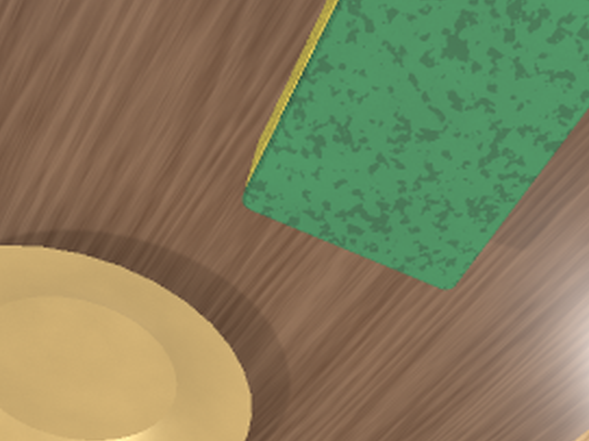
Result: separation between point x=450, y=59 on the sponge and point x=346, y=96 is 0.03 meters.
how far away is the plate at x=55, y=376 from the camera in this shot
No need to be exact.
~0.32 meters
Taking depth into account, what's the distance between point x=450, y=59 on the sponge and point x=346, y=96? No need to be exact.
0.03 meters
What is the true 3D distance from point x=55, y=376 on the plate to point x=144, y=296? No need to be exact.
~0.07 meters
